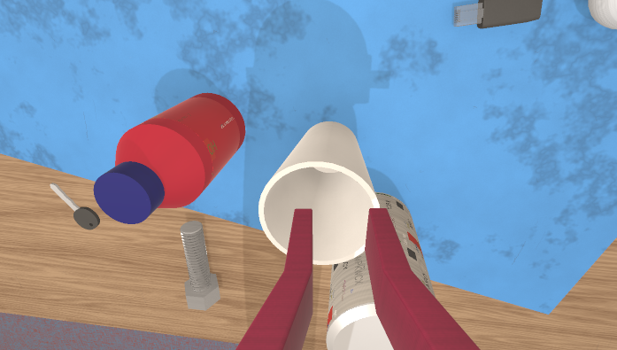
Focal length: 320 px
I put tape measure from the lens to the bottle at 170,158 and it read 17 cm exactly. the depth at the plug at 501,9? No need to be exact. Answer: It's 19 cm away.
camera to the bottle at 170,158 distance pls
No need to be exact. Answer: Depth: 17 cm.
